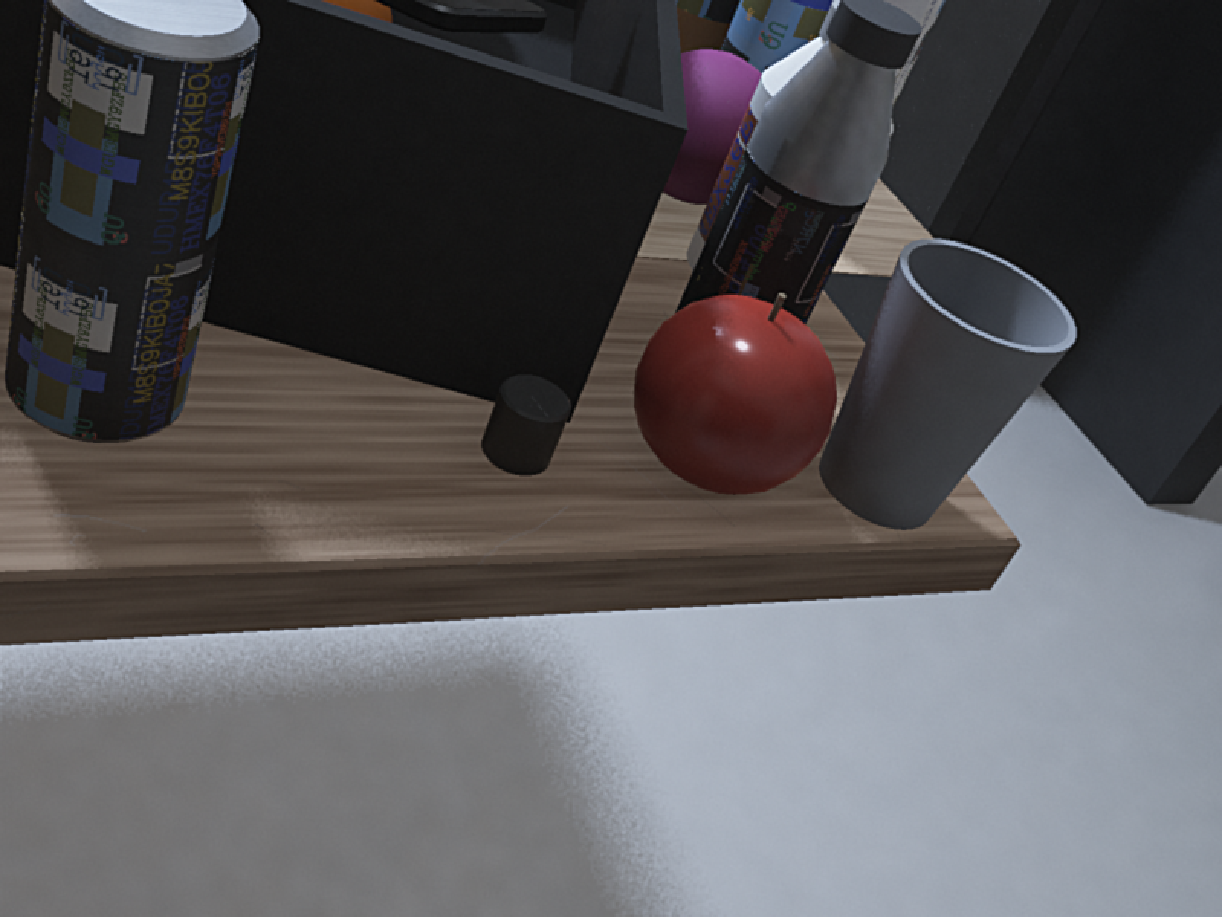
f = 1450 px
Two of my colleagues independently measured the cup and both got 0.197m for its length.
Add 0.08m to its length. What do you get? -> 0.277m
